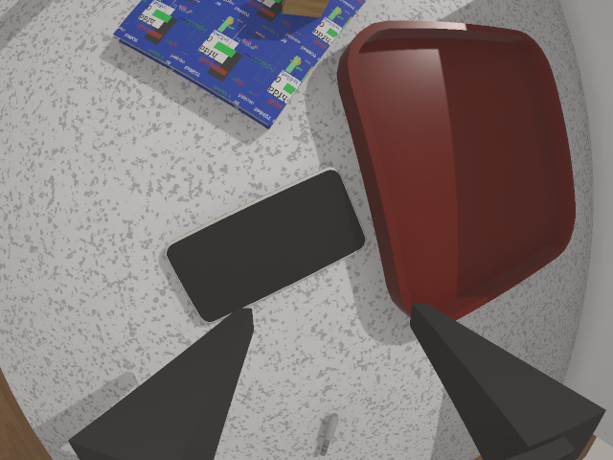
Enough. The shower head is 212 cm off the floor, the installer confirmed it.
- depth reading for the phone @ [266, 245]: 23 cm.
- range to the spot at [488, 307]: 30 cm.
